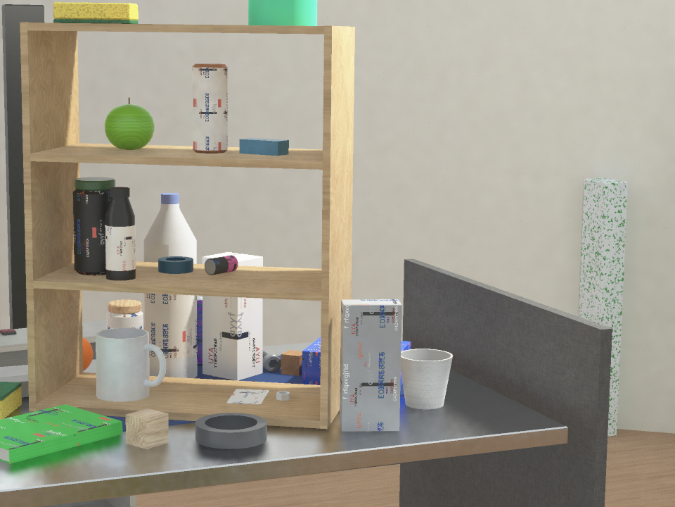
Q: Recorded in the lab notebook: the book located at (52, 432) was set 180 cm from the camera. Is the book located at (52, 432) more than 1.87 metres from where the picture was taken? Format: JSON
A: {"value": false}
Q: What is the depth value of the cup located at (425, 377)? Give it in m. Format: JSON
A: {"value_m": 1.98}
